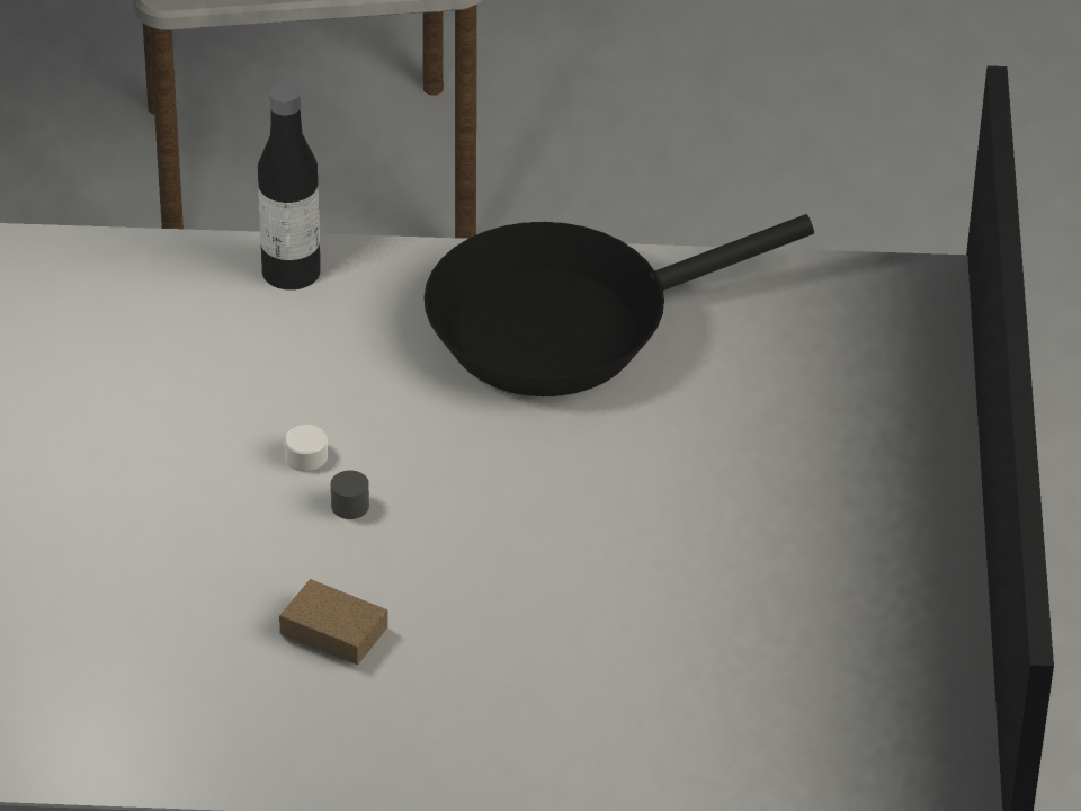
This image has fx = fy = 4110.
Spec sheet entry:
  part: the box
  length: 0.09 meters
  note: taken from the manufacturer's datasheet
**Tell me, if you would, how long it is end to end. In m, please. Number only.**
0.09

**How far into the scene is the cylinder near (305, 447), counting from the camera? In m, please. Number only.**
3.99

